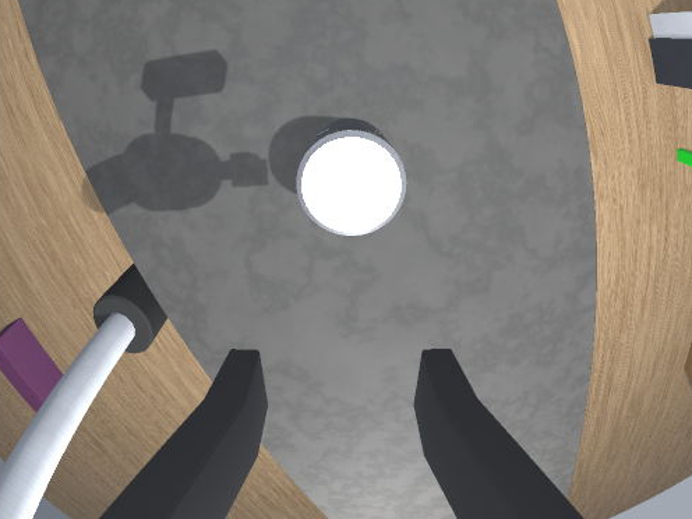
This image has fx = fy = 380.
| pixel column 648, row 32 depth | 989mm |
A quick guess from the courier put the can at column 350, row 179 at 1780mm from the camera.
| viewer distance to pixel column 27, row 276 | 1475mm |
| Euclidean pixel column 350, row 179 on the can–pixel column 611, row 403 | 2520mm |
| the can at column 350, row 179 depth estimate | 245mm |
